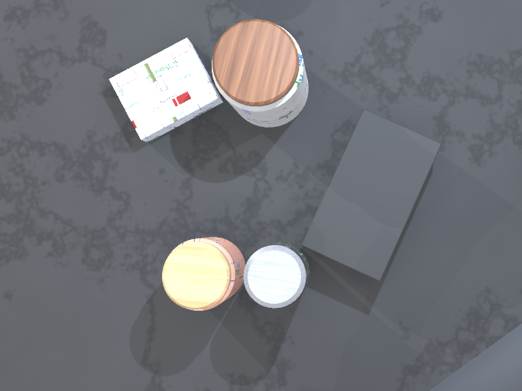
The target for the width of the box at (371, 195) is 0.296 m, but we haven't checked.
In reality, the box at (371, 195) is 0.079 m wide.
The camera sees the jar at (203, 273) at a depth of 0.774 m.
